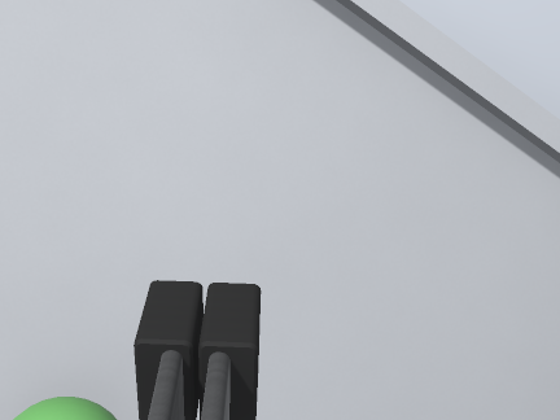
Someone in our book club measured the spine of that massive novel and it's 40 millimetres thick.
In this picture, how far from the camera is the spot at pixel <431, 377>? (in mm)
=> 212 mm
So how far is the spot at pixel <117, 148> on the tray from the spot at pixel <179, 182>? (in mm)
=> 17 mm
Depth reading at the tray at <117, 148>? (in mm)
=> 189 mm
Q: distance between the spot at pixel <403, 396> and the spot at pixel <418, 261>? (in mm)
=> 38 mm
